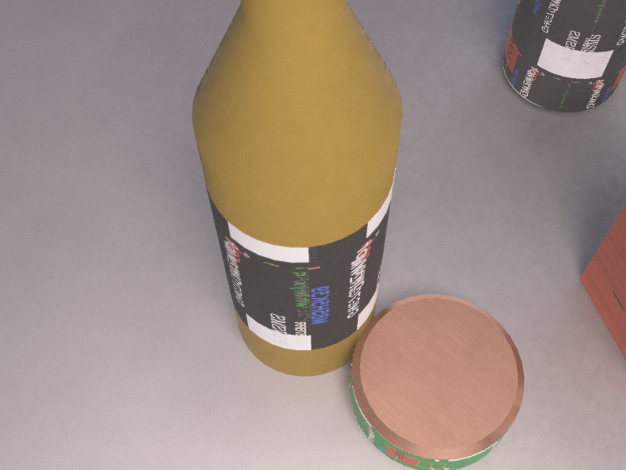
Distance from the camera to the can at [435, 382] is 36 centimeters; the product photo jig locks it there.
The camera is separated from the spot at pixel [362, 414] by 36 centimeters.
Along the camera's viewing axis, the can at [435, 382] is 36 centimeters out.
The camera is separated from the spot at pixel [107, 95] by 47.1 centimeters.
